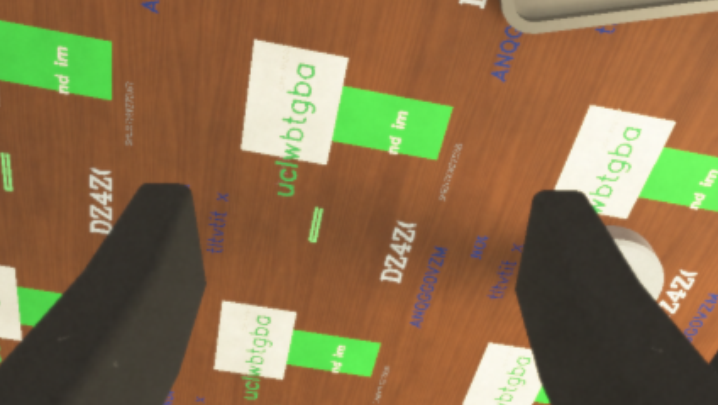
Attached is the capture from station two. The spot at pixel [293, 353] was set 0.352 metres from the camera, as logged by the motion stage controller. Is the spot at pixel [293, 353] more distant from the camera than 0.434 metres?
No

